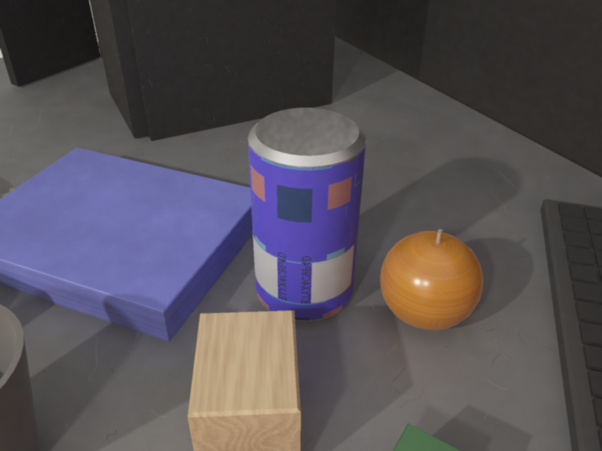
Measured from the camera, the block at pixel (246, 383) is 10.3 in away.
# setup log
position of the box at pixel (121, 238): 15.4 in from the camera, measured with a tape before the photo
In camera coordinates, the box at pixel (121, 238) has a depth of 15.4 in.
